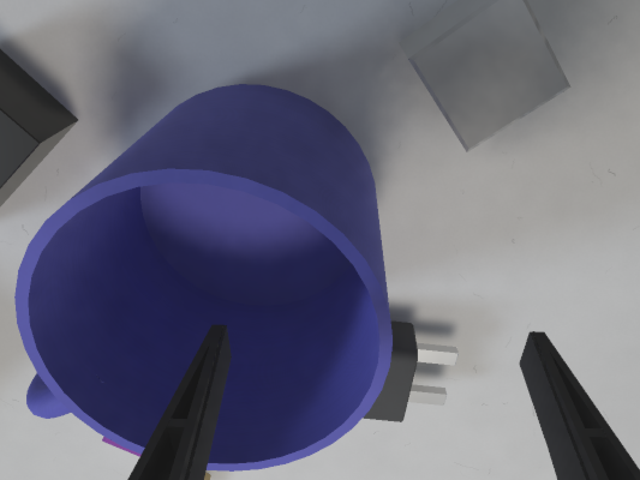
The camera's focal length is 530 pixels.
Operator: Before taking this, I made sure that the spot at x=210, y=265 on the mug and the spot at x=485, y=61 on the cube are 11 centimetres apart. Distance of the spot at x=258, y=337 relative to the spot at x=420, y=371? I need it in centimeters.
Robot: 7.1 centimetres.
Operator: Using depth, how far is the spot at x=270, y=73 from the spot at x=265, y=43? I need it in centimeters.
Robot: 0.8 centimetres.
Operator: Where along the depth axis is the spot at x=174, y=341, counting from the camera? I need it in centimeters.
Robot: 16.4 centimetres.
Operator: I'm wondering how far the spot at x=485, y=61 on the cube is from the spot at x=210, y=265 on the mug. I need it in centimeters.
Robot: 11 centimetres.
